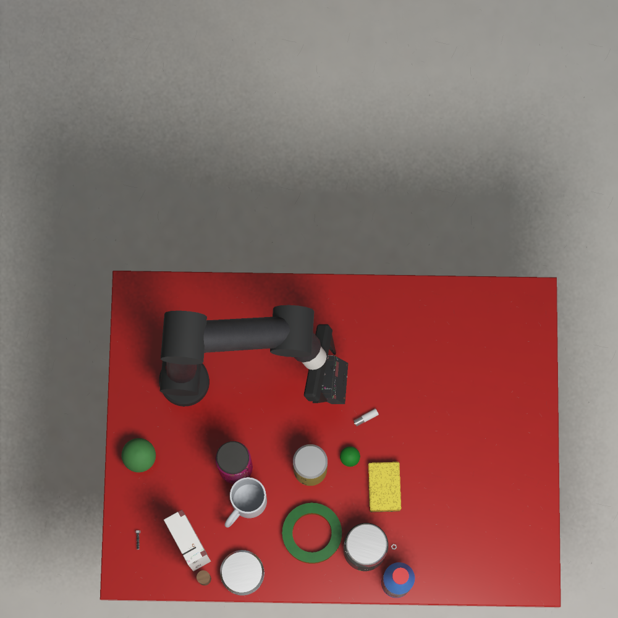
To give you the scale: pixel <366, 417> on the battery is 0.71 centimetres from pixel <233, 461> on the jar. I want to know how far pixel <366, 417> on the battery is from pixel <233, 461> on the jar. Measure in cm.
Roughly 31 centimetres. The 0.71 centimetres figure must have the wrong number or unit.
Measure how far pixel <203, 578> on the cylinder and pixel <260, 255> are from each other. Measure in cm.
116 centimetres
